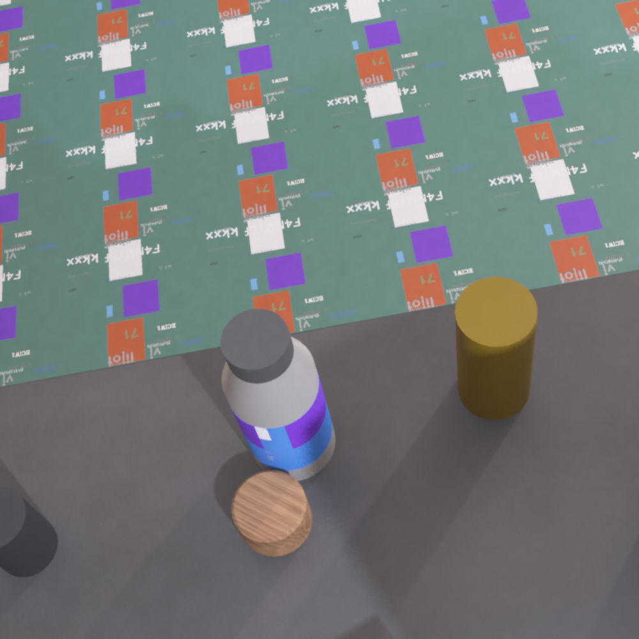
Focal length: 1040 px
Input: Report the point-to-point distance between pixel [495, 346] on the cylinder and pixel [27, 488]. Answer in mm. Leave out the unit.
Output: 257
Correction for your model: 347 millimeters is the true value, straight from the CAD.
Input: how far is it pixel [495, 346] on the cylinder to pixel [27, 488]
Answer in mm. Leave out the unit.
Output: 347
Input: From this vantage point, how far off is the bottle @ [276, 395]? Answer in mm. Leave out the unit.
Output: 614
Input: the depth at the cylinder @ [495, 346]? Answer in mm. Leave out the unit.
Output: 625
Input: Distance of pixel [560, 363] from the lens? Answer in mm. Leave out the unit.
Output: 731
